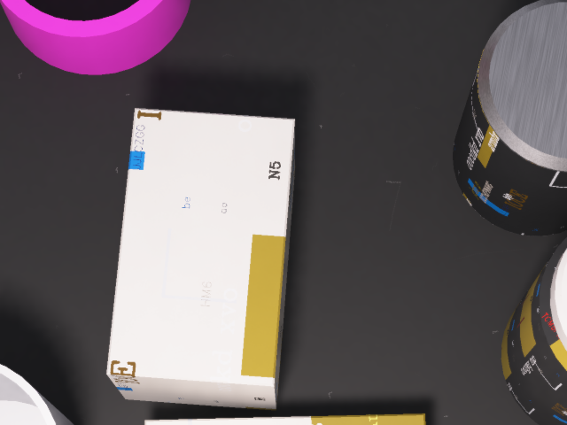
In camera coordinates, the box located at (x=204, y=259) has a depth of 0.622 meters.
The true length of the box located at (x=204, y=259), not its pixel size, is 0.129 meters.
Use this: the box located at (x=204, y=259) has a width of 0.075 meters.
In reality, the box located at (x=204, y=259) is 0.075 meters wide.
